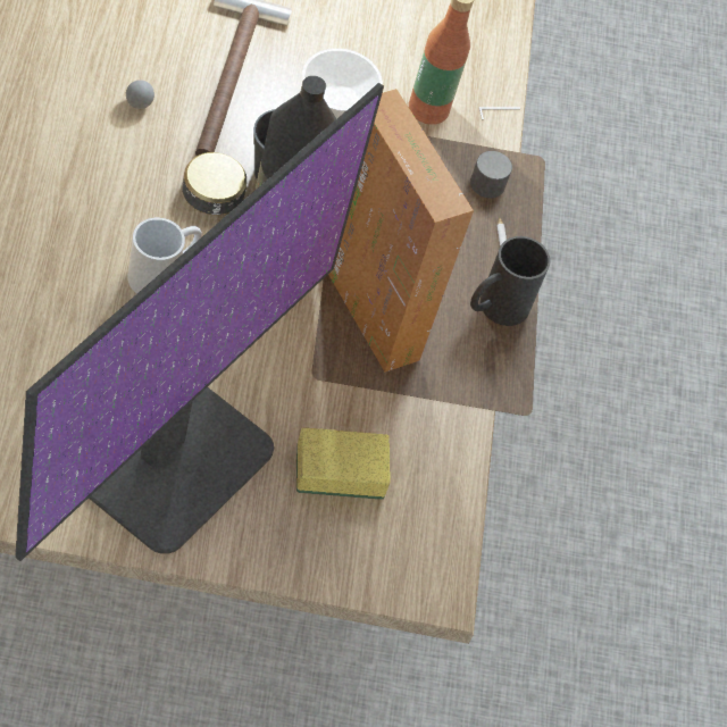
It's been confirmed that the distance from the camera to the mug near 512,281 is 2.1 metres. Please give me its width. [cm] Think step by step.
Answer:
Depth = 210.0 cm (from the question)
Edge pixels: (492, 269), (537, 292)
Size in the image = √((537 - 492)² + (292 - 269)²) = 51 px
Focal length ≈ 2020 px
Real size = depth · size in the image / focal length = 210.0 · 51 / 2020 = 5.3 cm
